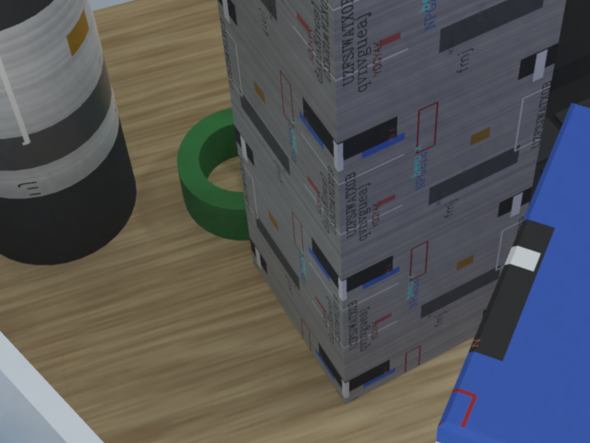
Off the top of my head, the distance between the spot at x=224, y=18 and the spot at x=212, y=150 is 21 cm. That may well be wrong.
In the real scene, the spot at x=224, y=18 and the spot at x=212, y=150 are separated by 12 cm, point to point.
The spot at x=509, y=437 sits 16 cm from the camera.
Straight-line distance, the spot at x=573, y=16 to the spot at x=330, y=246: 17 cm.
